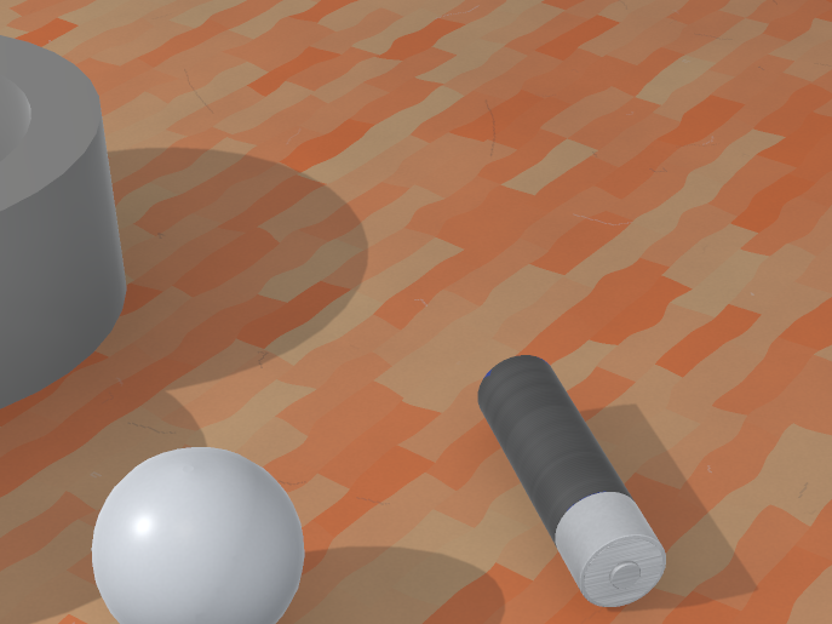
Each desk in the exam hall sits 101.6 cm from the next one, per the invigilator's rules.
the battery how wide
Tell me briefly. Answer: Around 1.7 cm, I'd say.
